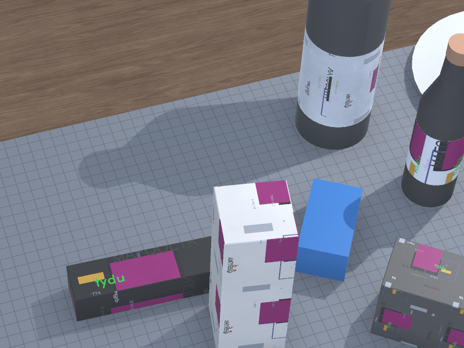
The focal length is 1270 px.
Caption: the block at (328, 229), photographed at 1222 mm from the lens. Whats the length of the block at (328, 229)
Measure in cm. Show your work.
Depth: about 122.2 cm (from the question)
Edges: (318, 275), (337, 183)
Size in pixels = sqrt((337 - 318)^2 + (275 - 183)^2) = 94 px
Physical size = depth * size in pixels / focal length = 122.2 * 94 / 1270 = 9.0 cm
